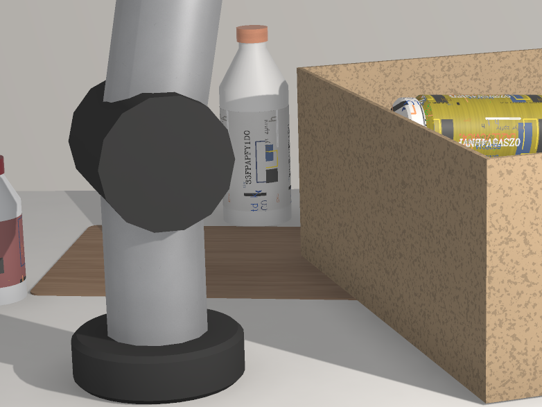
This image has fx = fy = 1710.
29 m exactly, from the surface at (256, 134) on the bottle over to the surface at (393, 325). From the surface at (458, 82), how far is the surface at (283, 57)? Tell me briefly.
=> It's about 2.662 m.
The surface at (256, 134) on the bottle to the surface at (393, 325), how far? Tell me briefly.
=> I think there's been a mix-up: it looks like 0.354 m, not 29 m.
